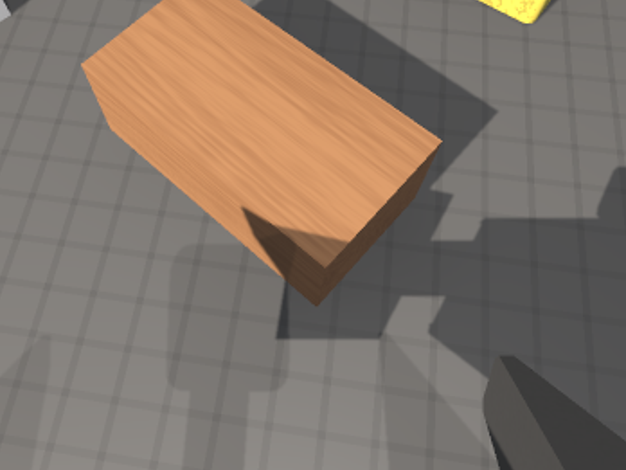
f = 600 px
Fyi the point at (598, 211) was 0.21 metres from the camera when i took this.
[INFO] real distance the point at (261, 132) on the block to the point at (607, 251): 0.119 metres
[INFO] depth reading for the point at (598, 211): 0.21 metres
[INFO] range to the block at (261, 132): 0.171 metres
